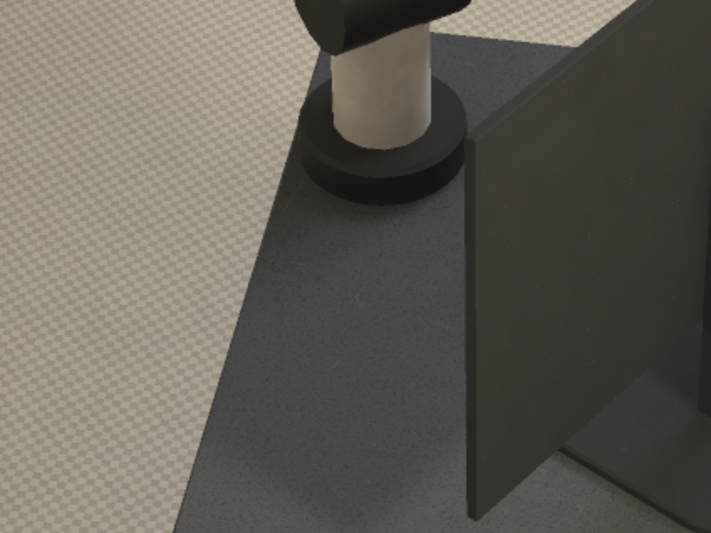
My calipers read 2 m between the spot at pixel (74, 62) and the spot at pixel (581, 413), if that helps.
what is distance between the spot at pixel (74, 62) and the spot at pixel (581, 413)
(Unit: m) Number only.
2
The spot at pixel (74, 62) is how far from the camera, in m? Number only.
4.5
